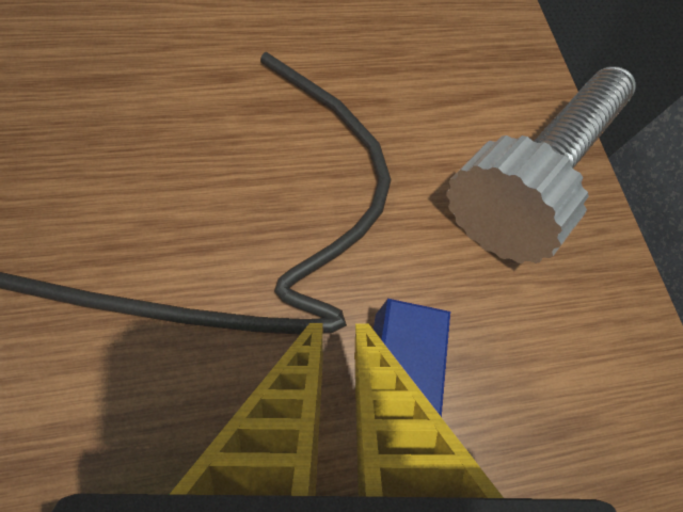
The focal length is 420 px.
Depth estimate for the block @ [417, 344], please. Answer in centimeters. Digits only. 13.9
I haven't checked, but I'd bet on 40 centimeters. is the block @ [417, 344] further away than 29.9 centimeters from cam no
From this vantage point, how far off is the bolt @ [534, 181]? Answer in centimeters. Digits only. 14.3
